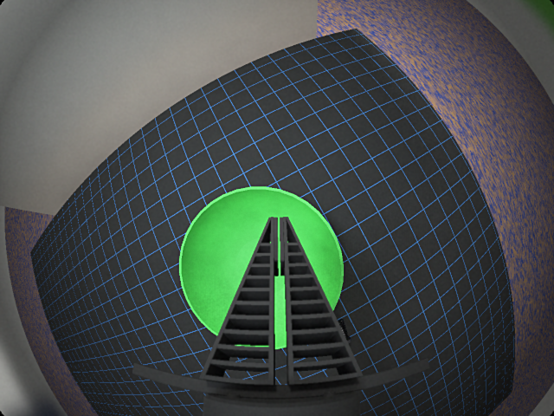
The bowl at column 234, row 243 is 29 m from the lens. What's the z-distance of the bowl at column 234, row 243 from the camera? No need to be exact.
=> 29 m can't be right. It looks like about 29 cm.
